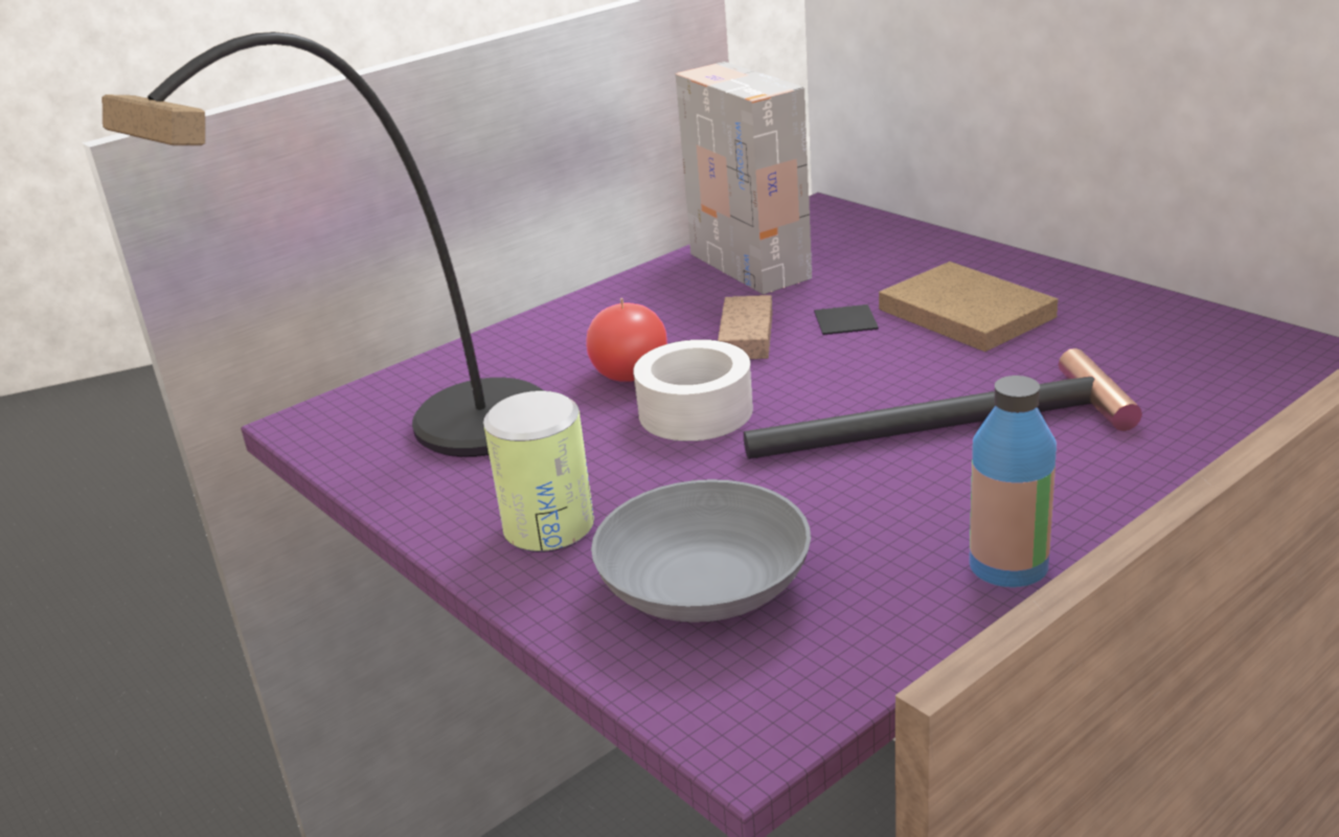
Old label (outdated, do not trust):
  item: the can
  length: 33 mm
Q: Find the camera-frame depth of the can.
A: 998 mm
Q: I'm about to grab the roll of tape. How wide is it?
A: 102 mm
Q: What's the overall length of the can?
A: 126 mm
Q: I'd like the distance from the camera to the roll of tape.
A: 1153 mm
